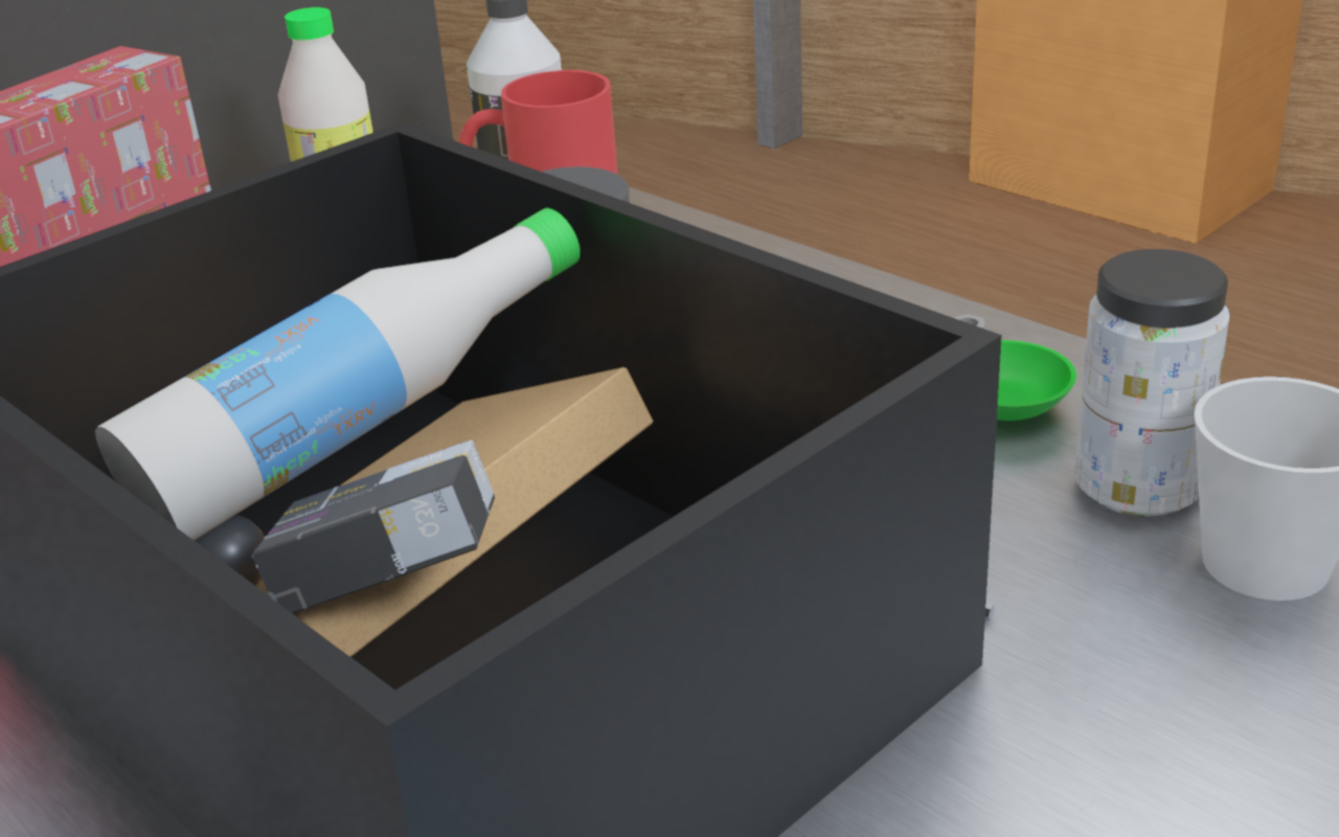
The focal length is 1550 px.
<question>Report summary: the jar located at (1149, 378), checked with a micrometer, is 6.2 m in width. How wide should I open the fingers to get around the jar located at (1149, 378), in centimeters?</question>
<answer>Roughly 6.2 centimeters. The 6.2 m figure must have the wrong number or unit.</answer>
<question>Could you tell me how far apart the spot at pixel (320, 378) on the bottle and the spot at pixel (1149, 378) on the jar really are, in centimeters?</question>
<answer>around 38.9 centimeters</answer>
